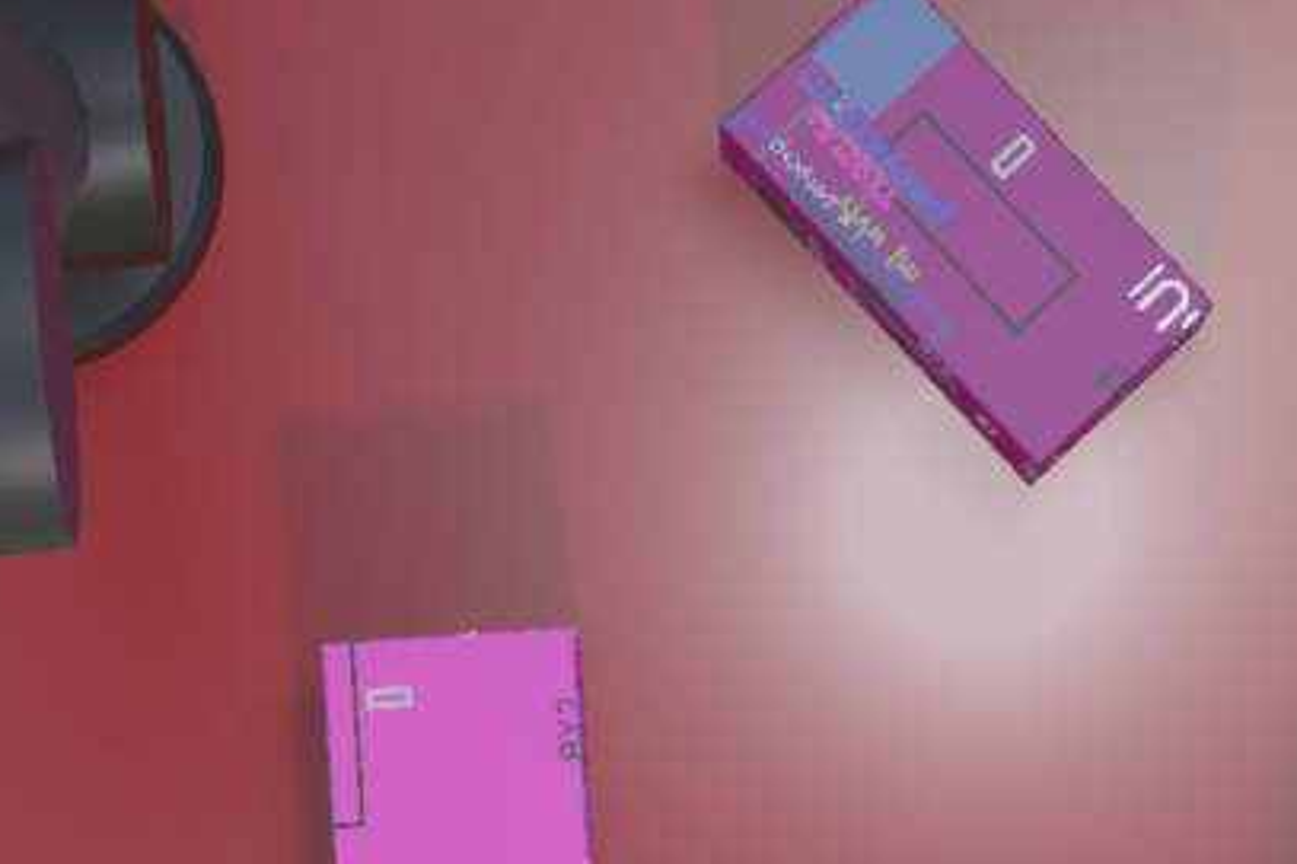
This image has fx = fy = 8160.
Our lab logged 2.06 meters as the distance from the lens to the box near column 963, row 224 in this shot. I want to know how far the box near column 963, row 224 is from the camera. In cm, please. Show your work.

Depth = 206.0 cm (from the question)
No estimate is needed, so the answer is 206.0 cm.
